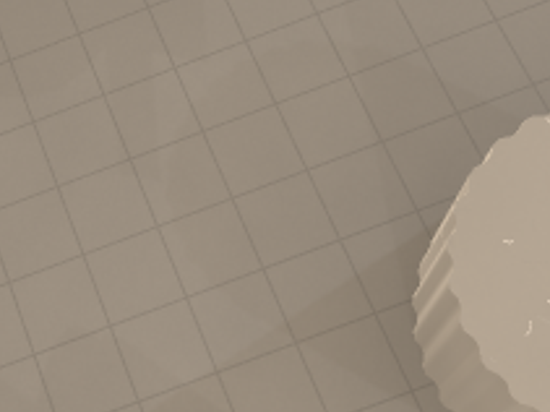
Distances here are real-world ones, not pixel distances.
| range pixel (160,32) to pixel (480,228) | 72 mm |
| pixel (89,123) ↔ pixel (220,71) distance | 25 mm |
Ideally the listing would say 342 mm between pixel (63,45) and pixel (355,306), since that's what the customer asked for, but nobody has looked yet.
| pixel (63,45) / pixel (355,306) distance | 70 mm |
